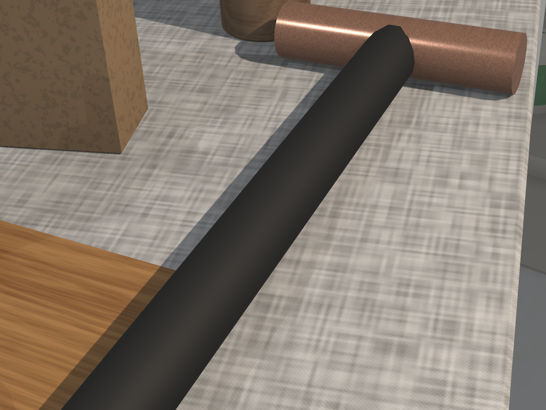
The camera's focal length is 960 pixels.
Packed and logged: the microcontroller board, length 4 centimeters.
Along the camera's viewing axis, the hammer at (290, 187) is 33 centimeters out.
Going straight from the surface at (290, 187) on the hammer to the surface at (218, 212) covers 4 centimeters.
